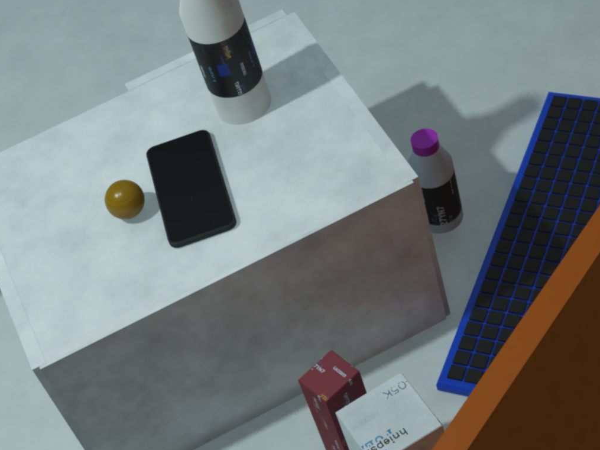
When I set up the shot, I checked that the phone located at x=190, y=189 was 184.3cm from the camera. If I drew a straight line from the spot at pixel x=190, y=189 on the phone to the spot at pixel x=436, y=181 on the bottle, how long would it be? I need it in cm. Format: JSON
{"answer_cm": 38.7}
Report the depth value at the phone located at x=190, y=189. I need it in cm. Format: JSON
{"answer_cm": 184.3}
